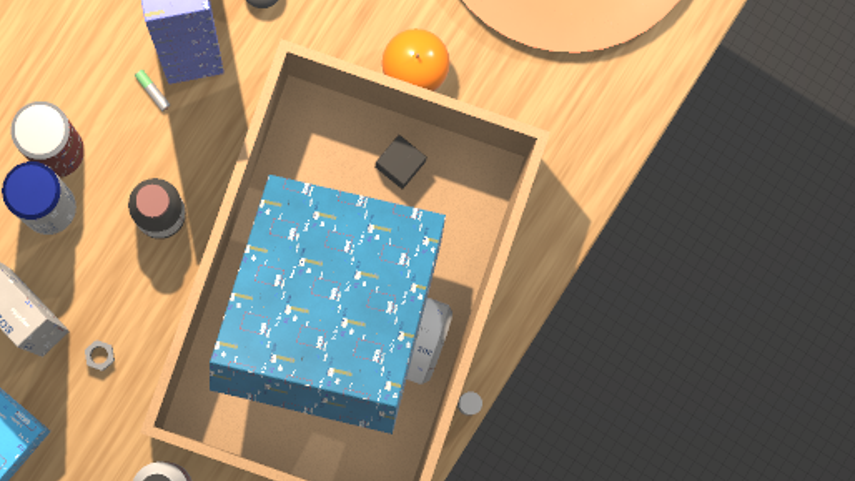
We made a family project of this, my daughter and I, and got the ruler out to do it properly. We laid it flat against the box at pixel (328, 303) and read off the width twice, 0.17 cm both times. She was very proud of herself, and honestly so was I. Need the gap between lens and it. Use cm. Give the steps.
0.17 cm can't be right, so I'll go by the picture.
Physical span ≈ 16.8 cm
Edges: (237, 280), (419, 325)
Span in pixels = √((419 - 237)² + (325 - 280)²) = 187 px
Focal length ≈ 2110 px
Distance from the camera = focal length × physical span / span in pixels = 2110 × 16.8 / 187 = 189.6 cm
